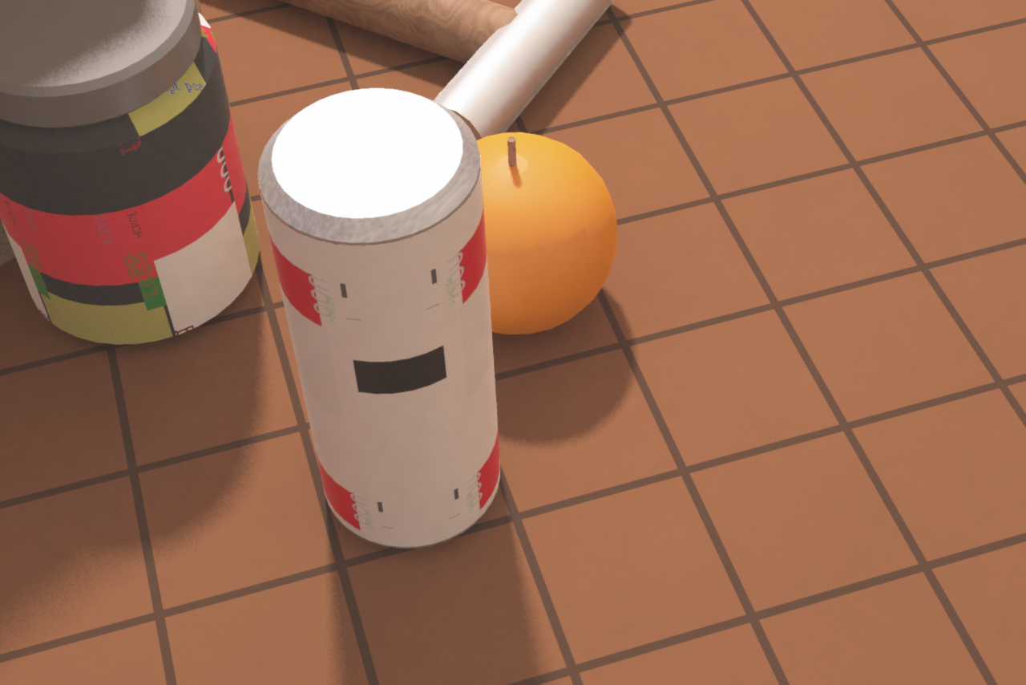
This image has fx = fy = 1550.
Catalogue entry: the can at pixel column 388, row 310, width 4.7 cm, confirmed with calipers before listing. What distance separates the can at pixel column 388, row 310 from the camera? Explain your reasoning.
Real span = 4.7 cm (given)
Edge pixels: (292, 339), (489, 297)
Apparent span = √((489 − 292)² + (339 − 297)²) = 201 px
Depth = focal length × real span ÷ apparent span = 1550 × 4.7 ÷ 201 = 36.2 cm
